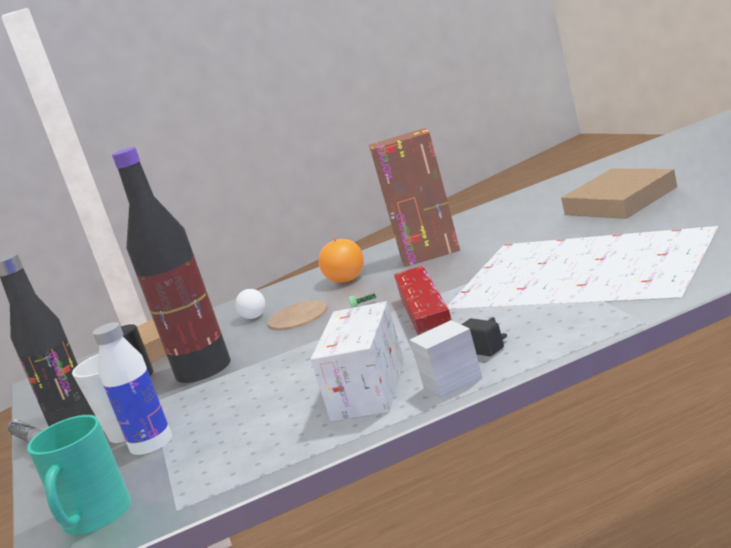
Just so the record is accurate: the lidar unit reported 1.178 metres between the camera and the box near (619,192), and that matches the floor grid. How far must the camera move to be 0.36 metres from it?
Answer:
0.818 metres.
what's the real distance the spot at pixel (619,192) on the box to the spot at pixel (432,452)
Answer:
About 1.246 metres.
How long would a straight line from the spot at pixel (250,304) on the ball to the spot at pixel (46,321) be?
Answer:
About 0.264 metres.
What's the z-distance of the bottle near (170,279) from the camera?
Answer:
About 1.022 metres.
